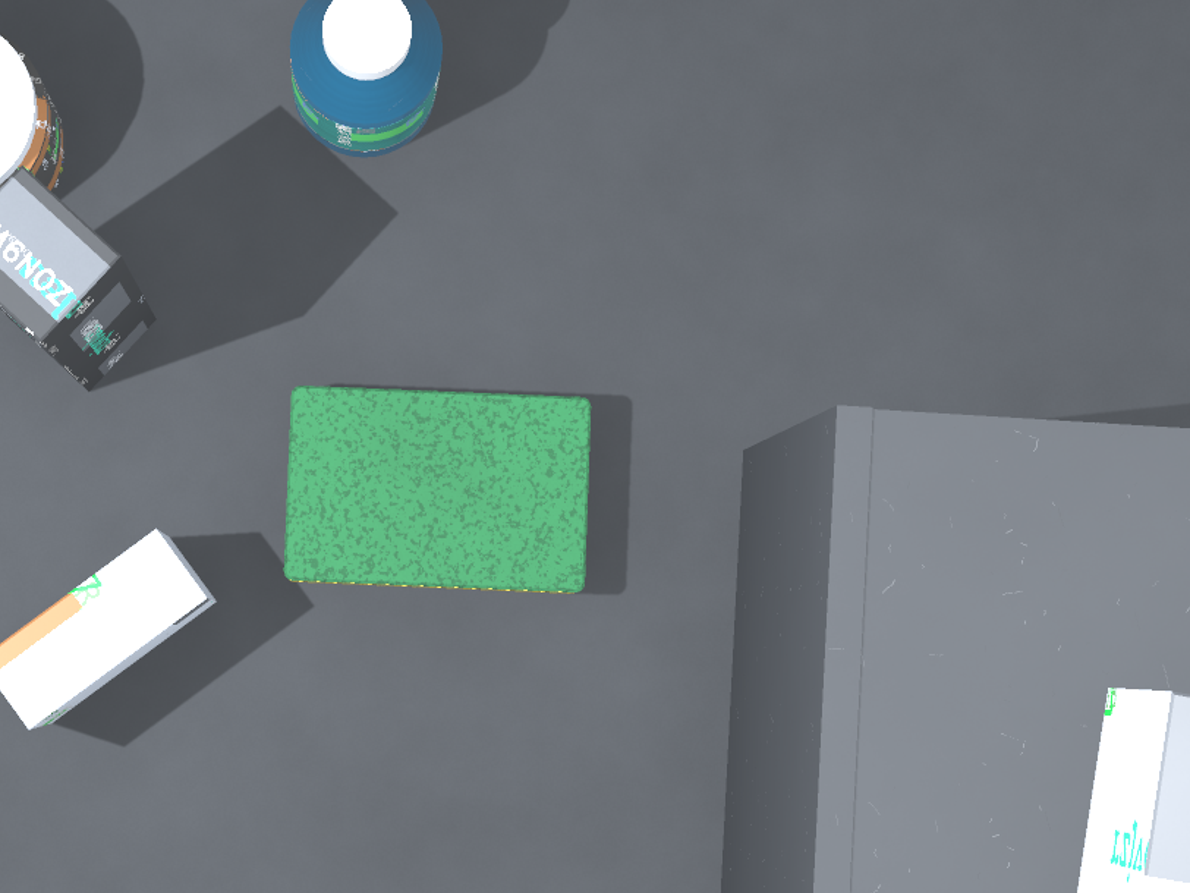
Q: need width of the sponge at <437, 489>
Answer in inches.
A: 2.8
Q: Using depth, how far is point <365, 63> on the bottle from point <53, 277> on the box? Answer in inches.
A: 6
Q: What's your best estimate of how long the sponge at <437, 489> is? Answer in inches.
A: 4.2
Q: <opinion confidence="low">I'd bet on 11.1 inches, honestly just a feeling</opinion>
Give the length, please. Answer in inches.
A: 4.2
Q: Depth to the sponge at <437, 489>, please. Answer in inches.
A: 45
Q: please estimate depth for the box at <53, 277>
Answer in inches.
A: 38.8
